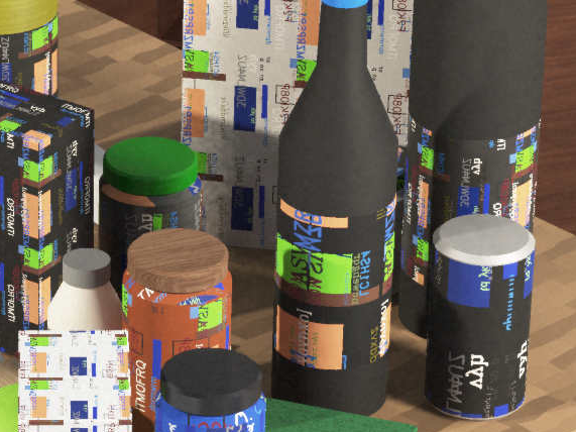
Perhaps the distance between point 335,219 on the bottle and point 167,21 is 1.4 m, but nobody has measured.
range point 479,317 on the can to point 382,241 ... 0.08 m
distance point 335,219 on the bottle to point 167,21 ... 1.28 m
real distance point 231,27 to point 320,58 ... 0.23 m
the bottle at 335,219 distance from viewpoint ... 2.38 m
